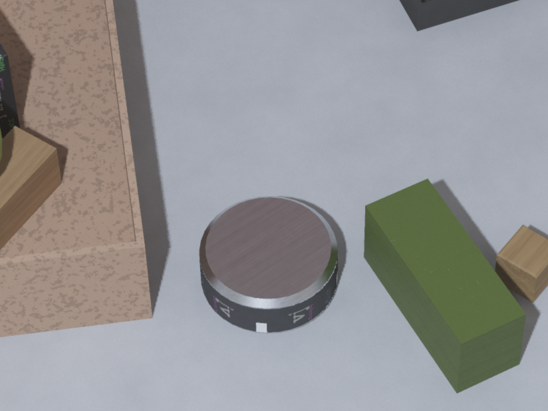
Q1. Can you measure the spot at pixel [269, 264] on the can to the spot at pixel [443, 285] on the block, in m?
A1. 0.11 m.

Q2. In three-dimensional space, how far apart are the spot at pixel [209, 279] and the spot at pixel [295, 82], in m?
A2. 0.19 m.

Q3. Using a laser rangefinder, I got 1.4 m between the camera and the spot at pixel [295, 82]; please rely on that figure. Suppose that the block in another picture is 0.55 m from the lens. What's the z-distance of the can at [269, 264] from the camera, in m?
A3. 1.28 m.

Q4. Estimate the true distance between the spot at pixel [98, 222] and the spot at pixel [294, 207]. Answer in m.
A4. 0.12 m.

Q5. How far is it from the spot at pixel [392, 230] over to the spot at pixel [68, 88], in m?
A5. 0.25 m.

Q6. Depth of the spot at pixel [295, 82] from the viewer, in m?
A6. 1.4 m.

